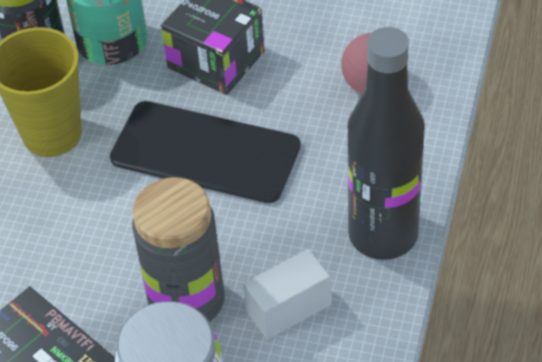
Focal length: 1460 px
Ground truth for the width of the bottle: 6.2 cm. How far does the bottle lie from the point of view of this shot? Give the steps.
True size = 6.2 cm (from the question)
Edges: (347, 142), (423, 142)
Size in the image = 423 - 347 = 76 px
Depth = focal length · true size / size in the image = 1460 · 6.2 / 76 = 119.1 cm
